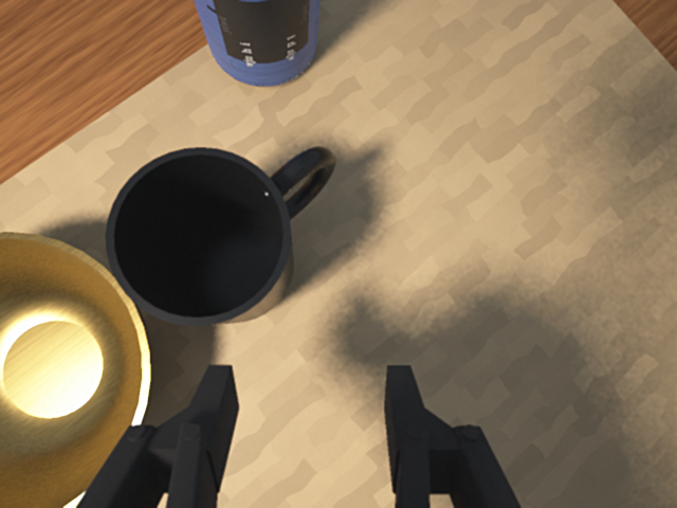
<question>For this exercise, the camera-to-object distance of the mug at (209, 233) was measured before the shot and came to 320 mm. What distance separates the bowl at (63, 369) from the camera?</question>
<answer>299 mm</answer>
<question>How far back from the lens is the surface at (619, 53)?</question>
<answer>375 mm</answer>
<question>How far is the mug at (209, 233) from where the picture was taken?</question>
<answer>320 mm</answer>
